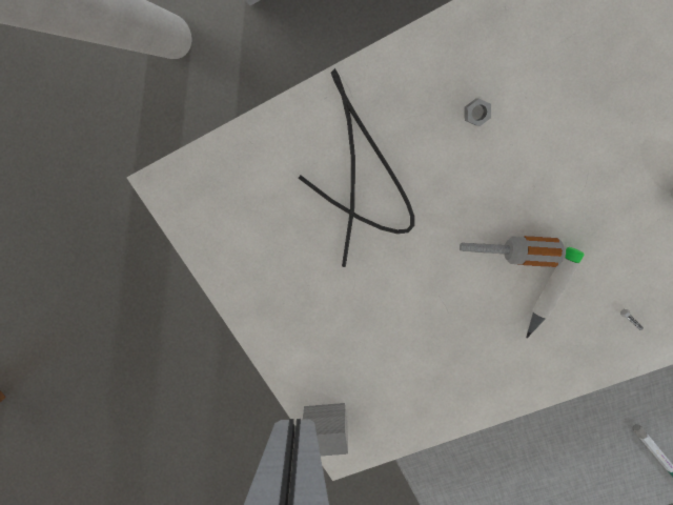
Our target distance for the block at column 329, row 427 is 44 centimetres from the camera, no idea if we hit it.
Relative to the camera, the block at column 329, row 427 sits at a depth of 35.7 centimetres.
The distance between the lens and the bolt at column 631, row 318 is 34 centimetres.
